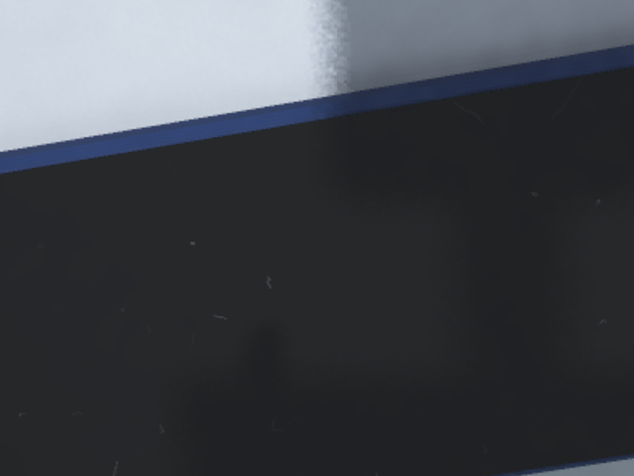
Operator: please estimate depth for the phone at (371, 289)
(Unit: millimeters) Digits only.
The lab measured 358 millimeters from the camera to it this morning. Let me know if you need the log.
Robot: 358
